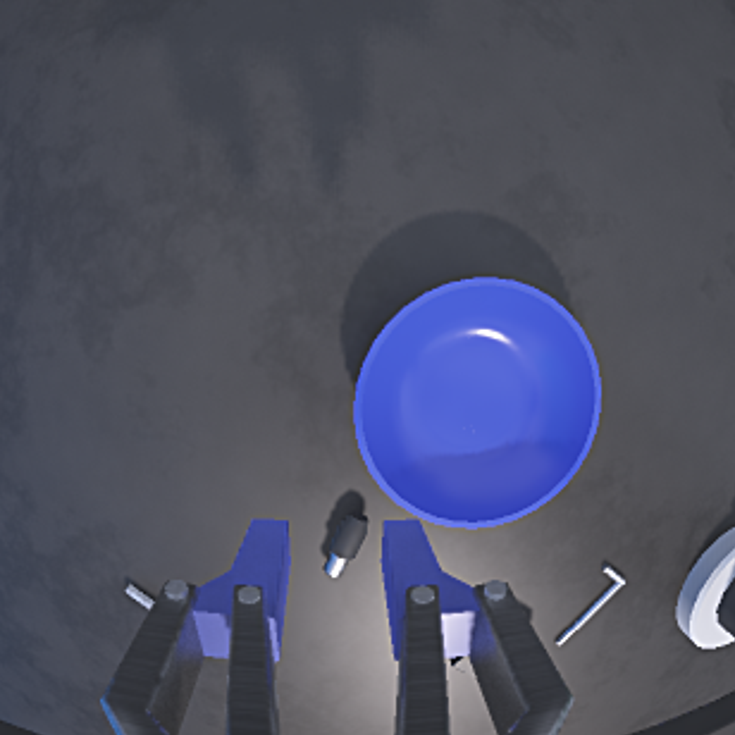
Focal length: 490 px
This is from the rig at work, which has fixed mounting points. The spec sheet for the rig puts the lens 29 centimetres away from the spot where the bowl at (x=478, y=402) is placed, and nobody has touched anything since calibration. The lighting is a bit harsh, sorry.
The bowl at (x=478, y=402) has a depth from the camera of 29 centimetres.
